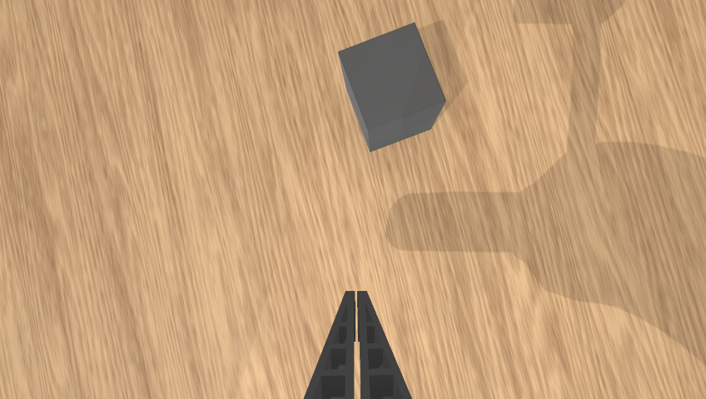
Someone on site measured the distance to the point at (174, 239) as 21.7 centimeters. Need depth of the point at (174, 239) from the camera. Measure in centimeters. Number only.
21.7
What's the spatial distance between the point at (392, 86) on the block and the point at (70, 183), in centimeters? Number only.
18.6
